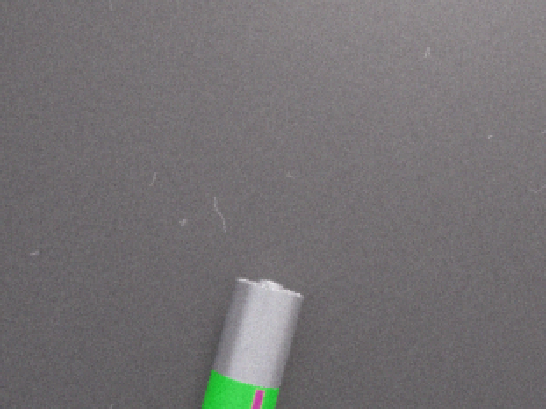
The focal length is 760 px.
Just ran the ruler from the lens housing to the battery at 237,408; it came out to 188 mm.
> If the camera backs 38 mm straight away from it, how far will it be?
226 mm
